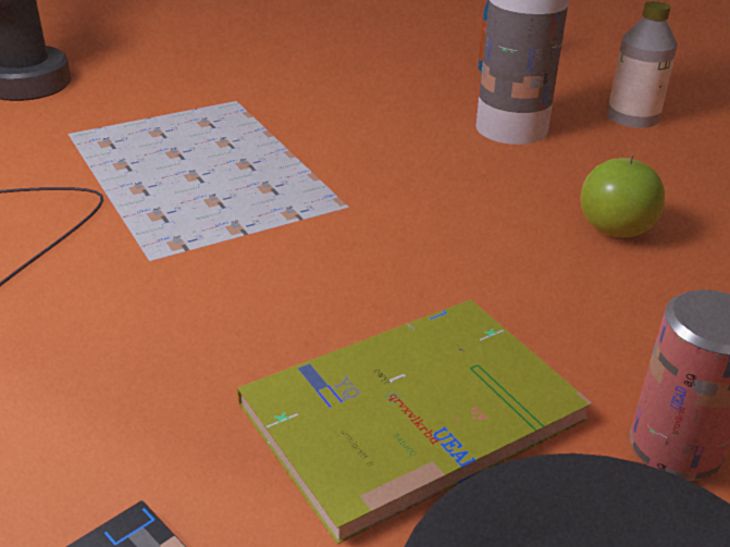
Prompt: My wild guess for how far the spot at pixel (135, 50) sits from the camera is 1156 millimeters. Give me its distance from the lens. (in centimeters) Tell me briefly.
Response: The z-distance from the camera to the spot at pixel (135, 50) is 121.7 centimetres.

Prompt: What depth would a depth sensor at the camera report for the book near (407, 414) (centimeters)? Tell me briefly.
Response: Along the camera's viewing axis, the book near (407, 414) is 60.4 centimetres out.

